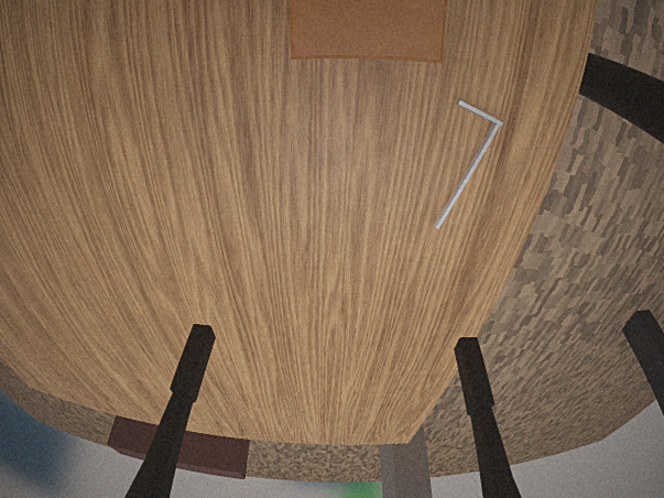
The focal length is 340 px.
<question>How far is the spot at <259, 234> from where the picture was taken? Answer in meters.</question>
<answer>0.22 meters</answer>
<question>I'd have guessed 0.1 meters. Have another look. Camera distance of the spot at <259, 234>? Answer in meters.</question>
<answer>0.22 meters</answer>
